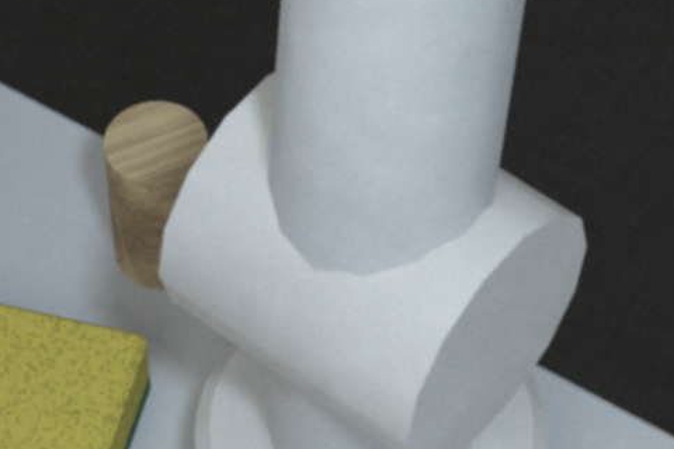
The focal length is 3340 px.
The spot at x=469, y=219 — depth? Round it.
77 centimeters
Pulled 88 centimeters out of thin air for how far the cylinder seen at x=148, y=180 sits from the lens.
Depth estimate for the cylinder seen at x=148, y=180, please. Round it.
89 centimeters
